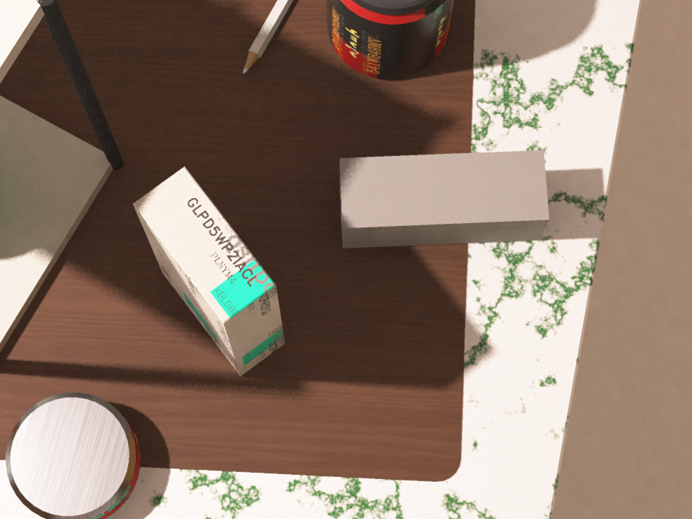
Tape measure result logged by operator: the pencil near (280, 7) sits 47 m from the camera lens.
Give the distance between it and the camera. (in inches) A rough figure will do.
47 m can't be right. It looks like about 47 inches.
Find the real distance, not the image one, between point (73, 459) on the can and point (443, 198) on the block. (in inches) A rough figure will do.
about 12 inches
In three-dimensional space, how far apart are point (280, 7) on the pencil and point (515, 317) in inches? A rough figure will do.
about 11 inches
